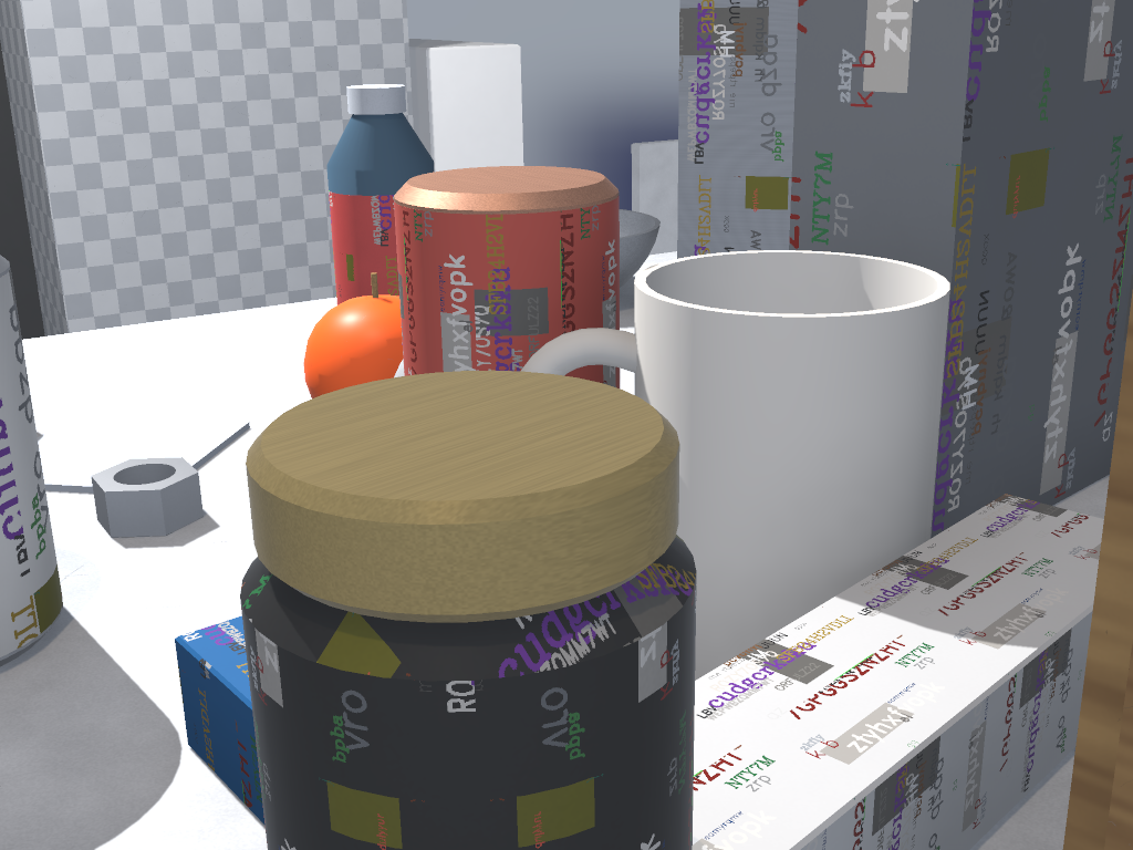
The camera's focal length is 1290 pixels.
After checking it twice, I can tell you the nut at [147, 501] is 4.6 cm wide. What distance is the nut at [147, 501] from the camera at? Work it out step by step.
Real span ≈ 4.6 cm (from the question)
Opposite edges: (95, 503), (199, 491)
Apparent span = sqrt((199 - 95)^2 + (503 - 491)^2) = 105 px
Distance from the camera = focal length * real span / apparent span = 1290 * 4.6 / 105 = 56.5 cm
